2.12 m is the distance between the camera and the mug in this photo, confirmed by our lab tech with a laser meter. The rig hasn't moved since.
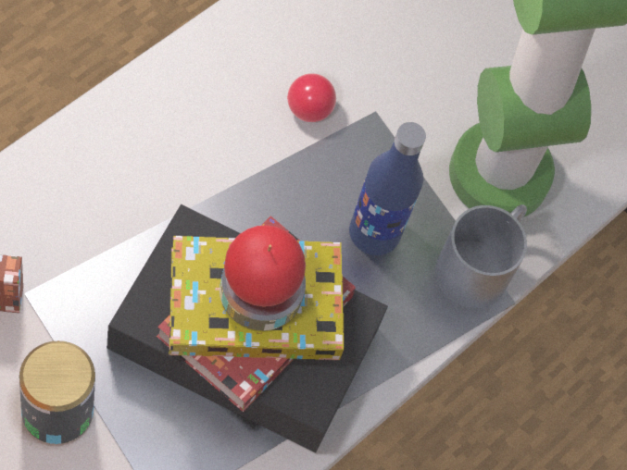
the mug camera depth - 2.12 m
